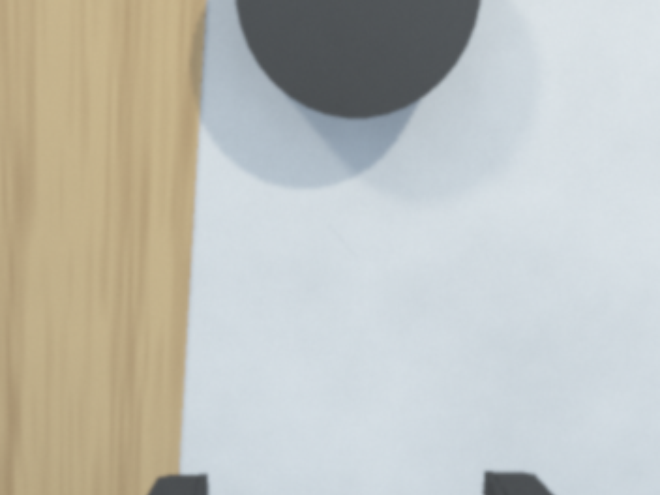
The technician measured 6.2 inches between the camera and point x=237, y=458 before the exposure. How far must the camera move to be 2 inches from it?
4.2 inches.

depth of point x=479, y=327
6.1 inches.

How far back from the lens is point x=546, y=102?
5.7 inches.

